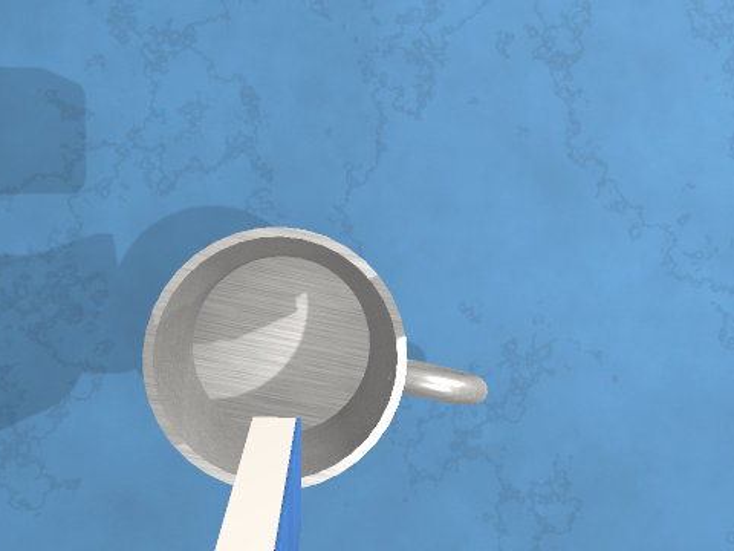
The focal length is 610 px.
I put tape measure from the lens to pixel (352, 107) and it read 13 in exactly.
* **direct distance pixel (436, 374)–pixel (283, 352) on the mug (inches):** 4
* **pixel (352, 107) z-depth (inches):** 13
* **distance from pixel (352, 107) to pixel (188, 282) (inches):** 6
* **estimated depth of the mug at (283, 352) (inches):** 12
